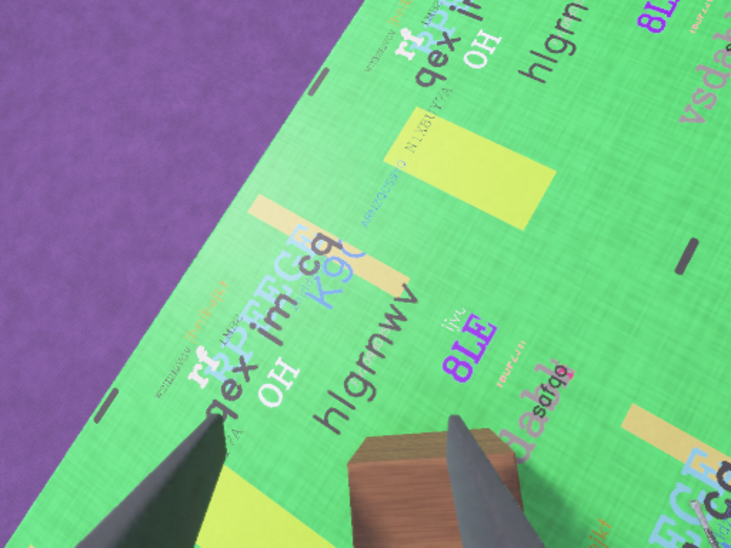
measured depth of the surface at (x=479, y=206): 0.238 m
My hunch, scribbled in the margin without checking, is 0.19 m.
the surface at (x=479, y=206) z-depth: 0.238 m
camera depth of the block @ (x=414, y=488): 0.156 m
